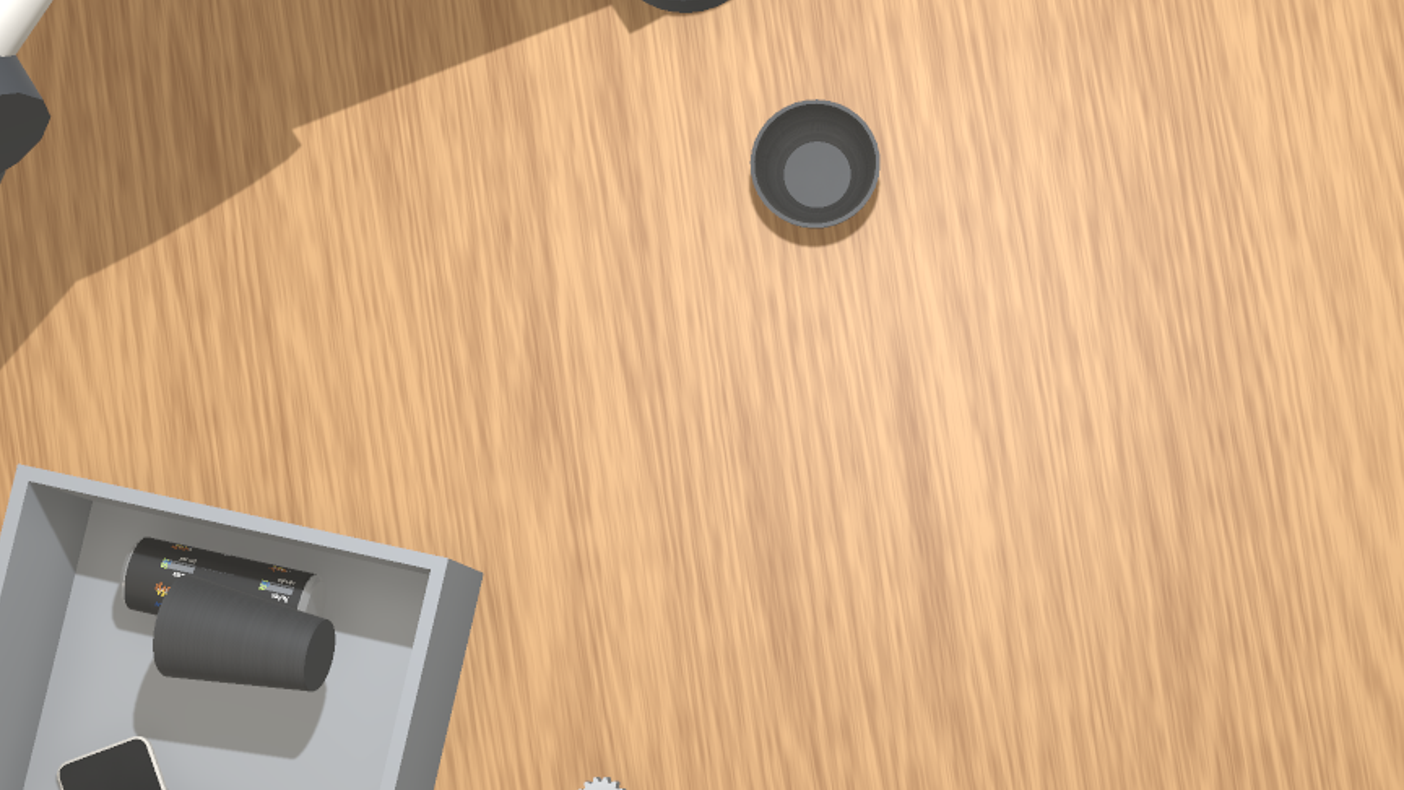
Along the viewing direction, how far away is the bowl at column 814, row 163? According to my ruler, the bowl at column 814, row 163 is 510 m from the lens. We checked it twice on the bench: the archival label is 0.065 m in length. 510 m can't be right. It looks like about 1.64 m.
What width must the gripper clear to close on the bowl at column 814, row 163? 0.09 m
